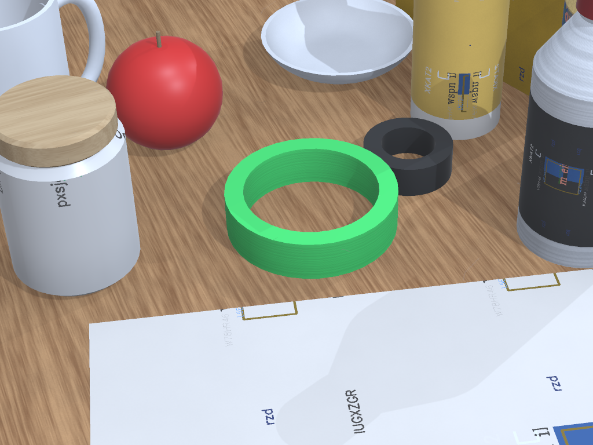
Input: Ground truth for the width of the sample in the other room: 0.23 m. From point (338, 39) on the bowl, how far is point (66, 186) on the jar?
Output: 0.3 m.
